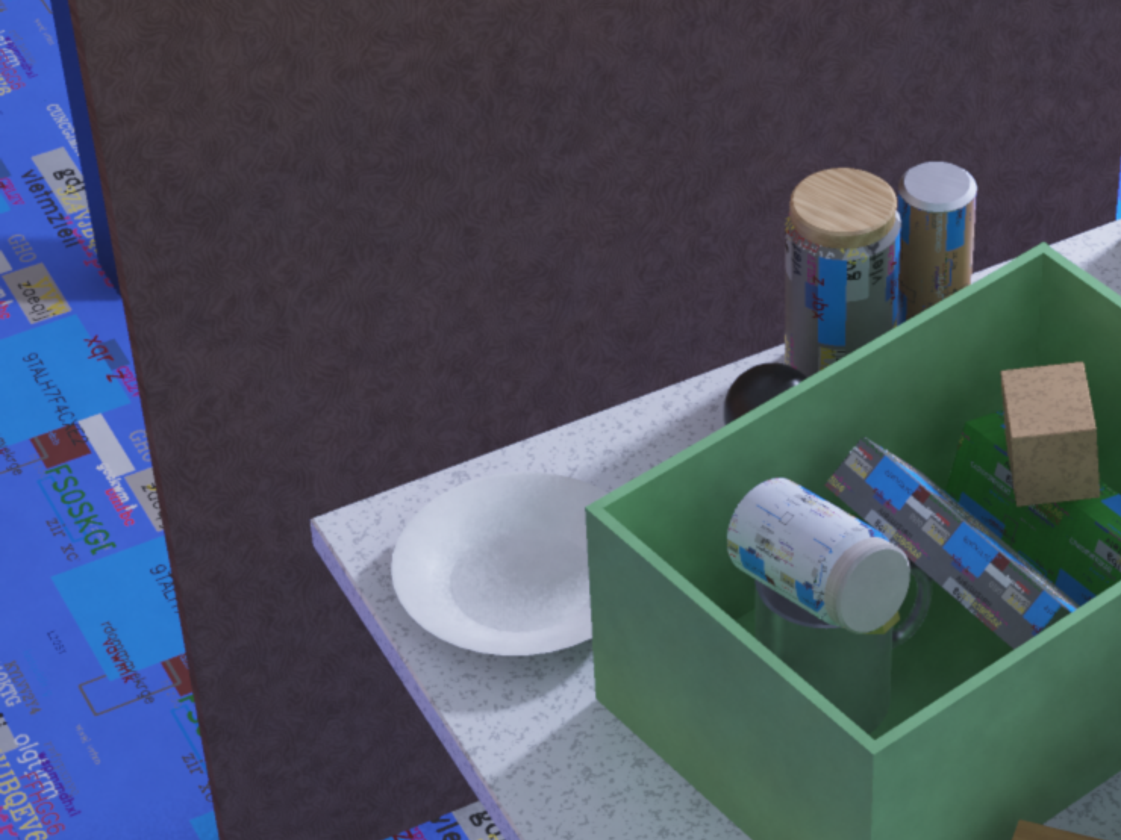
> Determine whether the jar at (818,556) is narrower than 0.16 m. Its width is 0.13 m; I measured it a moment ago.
yes
